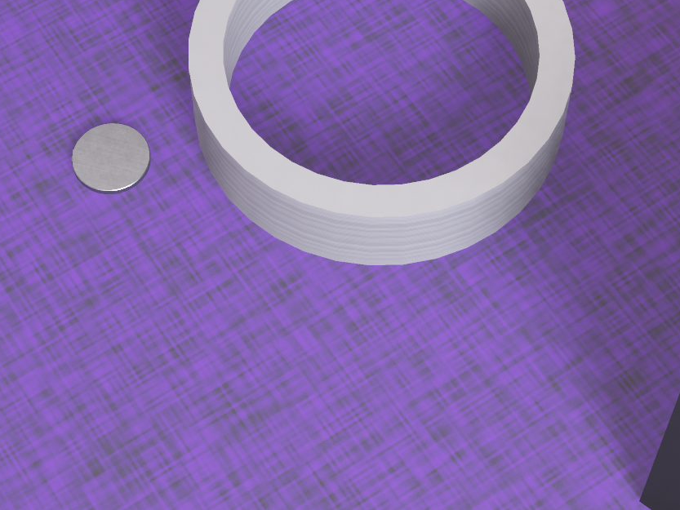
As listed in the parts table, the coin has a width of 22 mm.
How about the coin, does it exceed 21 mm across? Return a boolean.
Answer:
true
